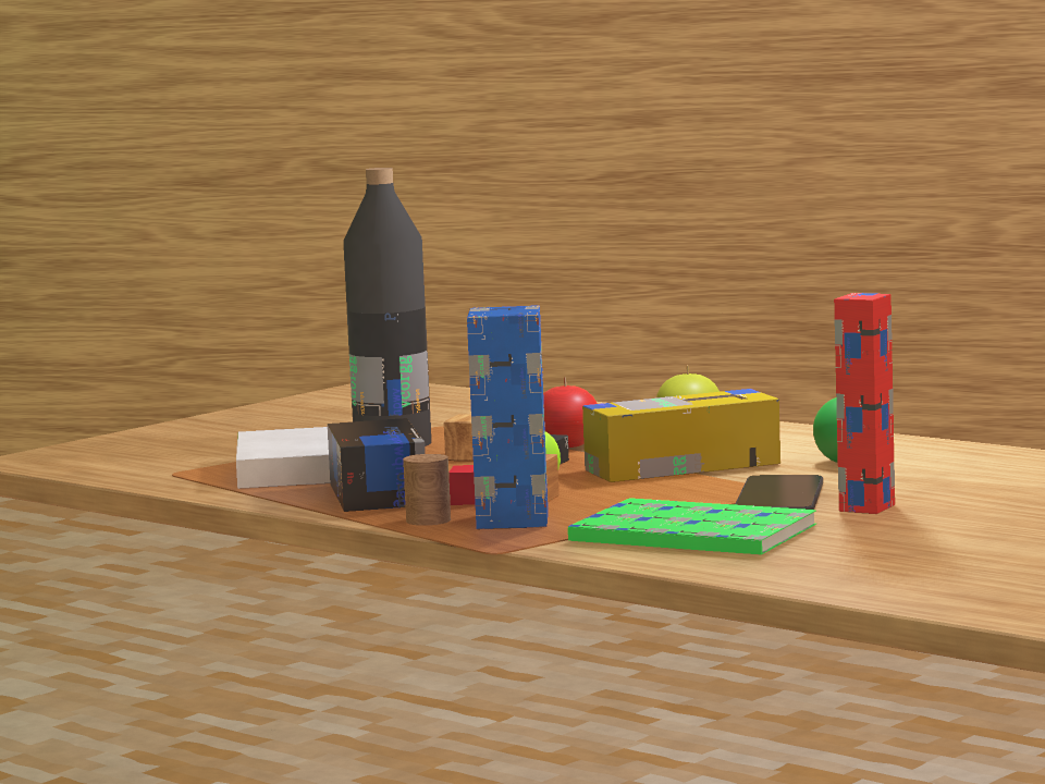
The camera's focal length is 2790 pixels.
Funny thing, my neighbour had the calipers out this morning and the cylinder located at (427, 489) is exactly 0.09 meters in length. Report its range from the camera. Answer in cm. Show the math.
Real size ≈ 9.0 cm (given)
Endpoints: (425, 454), (428, 523)
Size in the image = √((428 - 425)² + (523 - 454)²) = 69 px
Depth = focal length × real size / size in the image = 2790 × 9.0 / 69 = 363.9 cm
